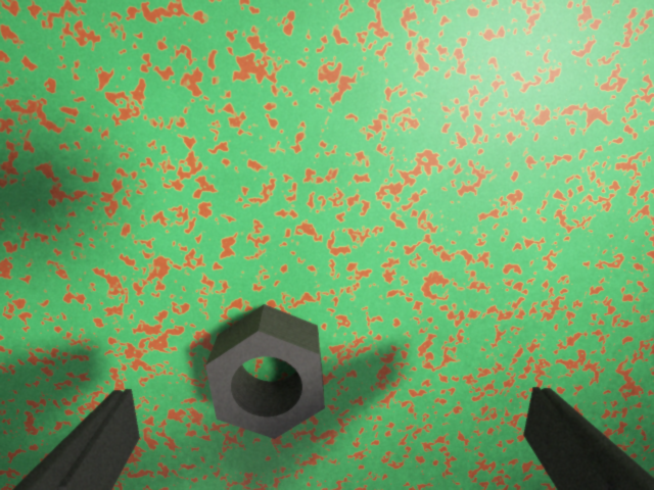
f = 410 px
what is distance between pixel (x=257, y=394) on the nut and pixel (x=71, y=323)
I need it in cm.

7.4 cm

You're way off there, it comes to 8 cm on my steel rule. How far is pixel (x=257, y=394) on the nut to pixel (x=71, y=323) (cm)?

8 cm

